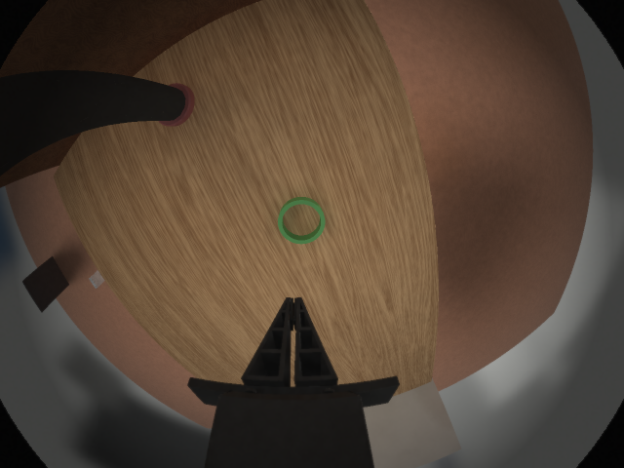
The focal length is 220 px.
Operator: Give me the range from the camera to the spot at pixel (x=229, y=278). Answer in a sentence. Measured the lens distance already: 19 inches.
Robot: Relative to the camera, the spot at pixel (x=229, y=278) sits at a depth of 19 inches.
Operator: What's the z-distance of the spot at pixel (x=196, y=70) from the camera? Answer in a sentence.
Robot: Relative to the camera, the spot at pixel (x=196, y=70) sits at a depth of 11.5 inches.
